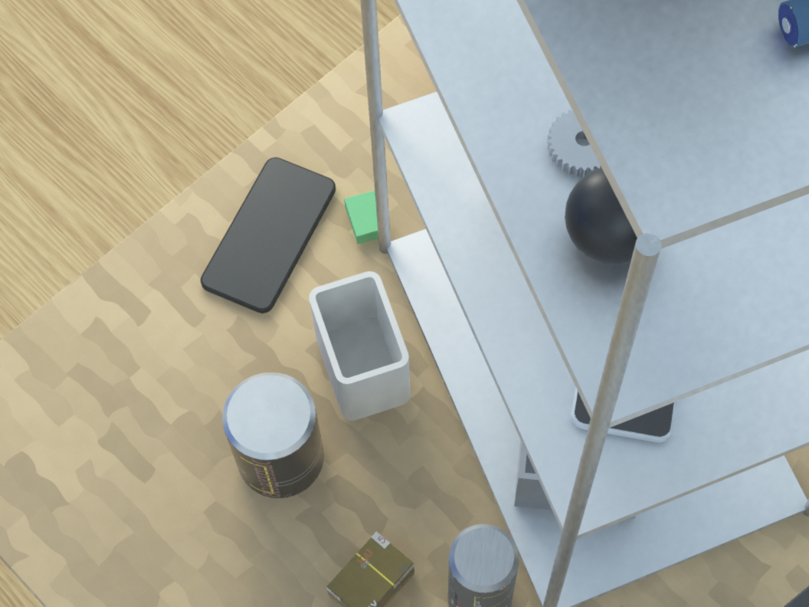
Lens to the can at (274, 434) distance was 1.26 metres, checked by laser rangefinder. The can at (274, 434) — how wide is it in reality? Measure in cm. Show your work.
Depth ~ 126.0 cm (as stated)
Edge pixels: (230, 446), (318, 424)
Size in the image = sqrt((318 - 230)**2 + (446 - 424)**2) = 91 px
Focal length ~ 1580 px
Actual size = depth * size in the image / focal length = 126.0 * 91 / 1580 = 7.3 cm
